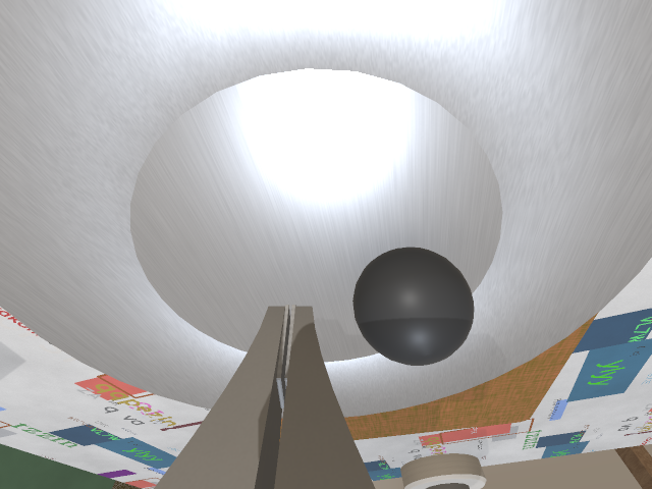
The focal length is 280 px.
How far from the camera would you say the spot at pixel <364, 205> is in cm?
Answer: 10.4cm.
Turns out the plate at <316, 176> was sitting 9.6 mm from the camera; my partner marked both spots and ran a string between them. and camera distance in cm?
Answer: I think there's been a mix-up: it looks like 9.6cm, not 9.6 mm.
